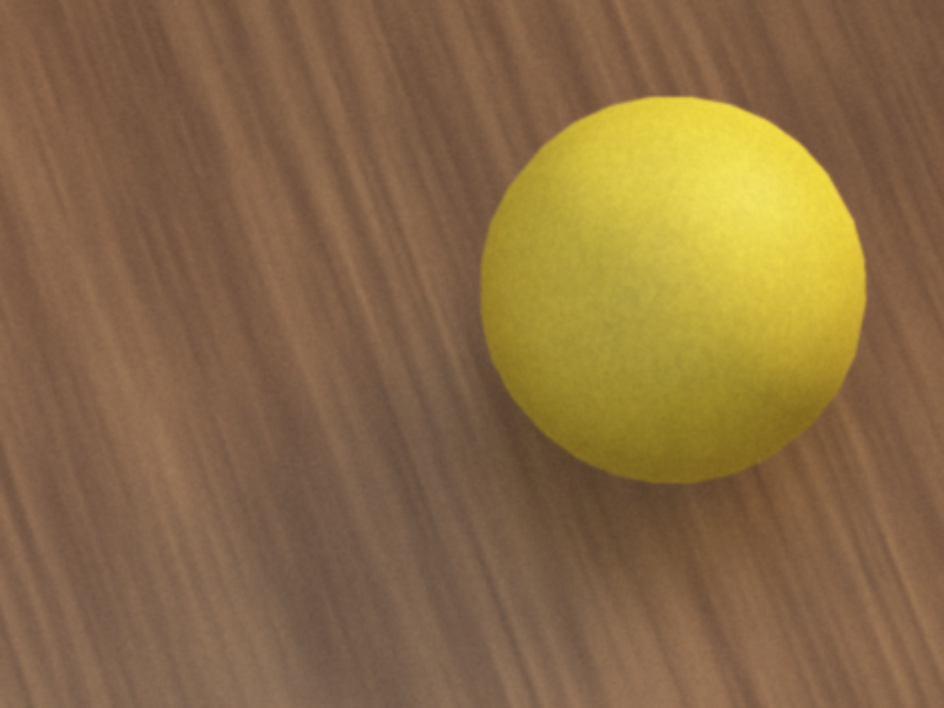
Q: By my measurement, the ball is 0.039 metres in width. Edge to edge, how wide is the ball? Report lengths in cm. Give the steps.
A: Actual size = 3.9 cm, as given
No estimate is needed, so the answer is 3.9 cm.
